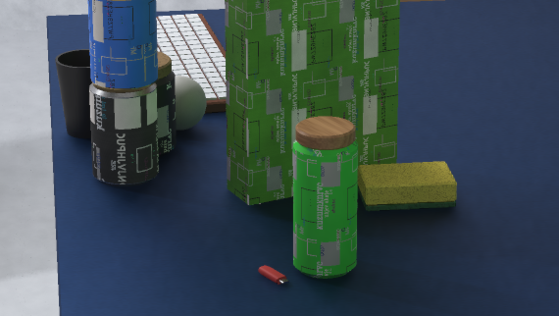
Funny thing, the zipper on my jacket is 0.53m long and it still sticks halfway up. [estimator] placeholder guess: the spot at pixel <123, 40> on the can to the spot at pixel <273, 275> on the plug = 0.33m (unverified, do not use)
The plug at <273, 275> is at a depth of 2.03m.
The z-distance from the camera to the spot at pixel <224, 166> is 2.32m.
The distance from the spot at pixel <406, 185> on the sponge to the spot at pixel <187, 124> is 0.33m.
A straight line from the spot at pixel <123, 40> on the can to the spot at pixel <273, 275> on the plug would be 0.34m long.
